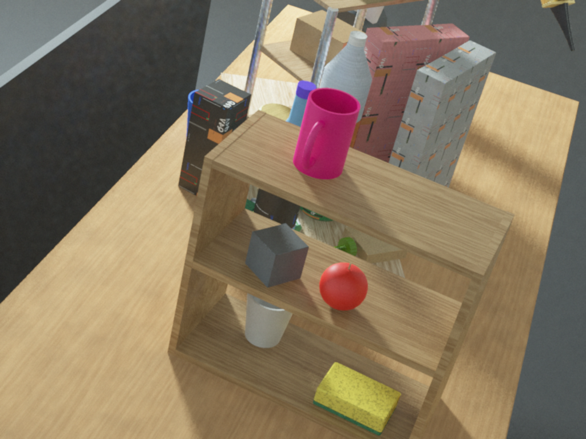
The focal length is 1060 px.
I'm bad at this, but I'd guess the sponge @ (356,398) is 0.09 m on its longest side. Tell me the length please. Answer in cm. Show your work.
Depth ≈ 148.8 cm
Edge pixels: (322, 381), (391, 415)
Size in the image = √((391 - 322)² + (415 - 381)²) = 77 px
Real size = depth × size in the image / focal length = 148.8 × 77 / 1060 = 10.8 cm
